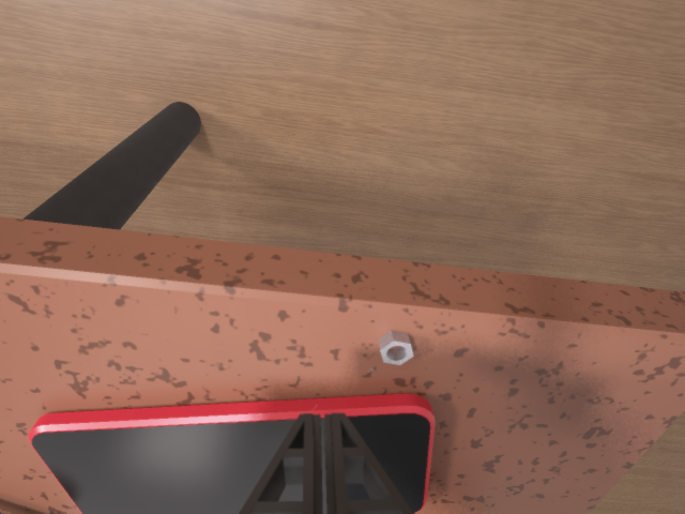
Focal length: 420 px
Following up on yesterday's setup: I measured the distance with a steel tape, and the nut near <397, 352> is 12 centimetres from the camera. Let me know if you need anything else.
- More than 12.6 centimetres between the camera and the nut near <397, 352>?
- No.
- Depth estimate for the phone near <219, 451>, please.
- 13.2 centimetres.
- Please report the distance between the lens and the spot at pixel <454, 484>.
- 16.1 centimetres.
